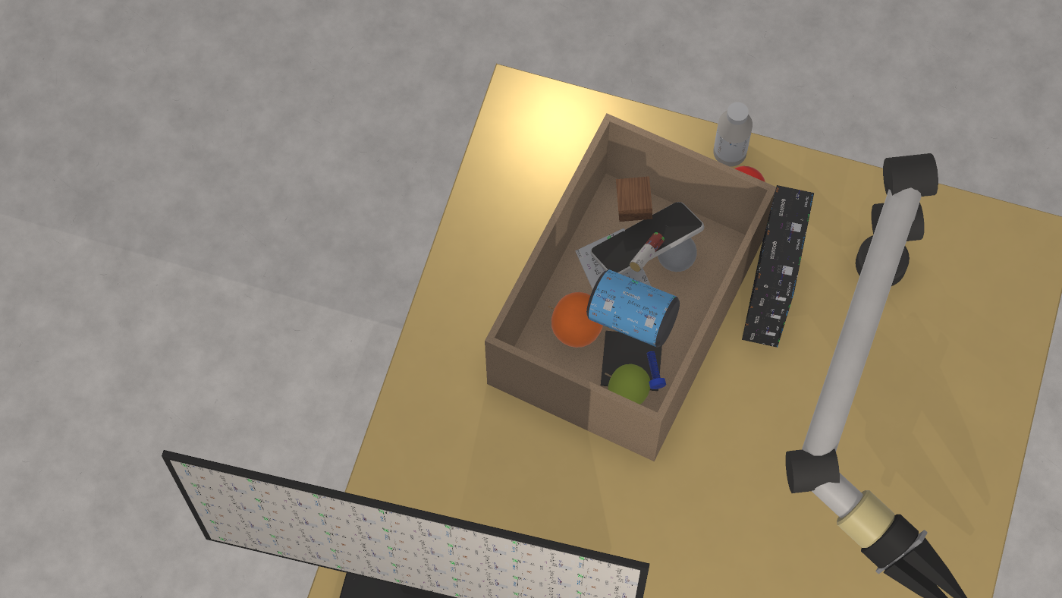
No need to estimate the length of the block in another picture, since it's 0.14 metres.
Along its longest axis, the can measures 0.12 metres.
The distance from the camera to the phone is 2.92 metres.
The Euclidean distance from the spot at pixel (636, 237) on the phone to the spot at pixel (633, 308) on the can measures 0.15 metres.
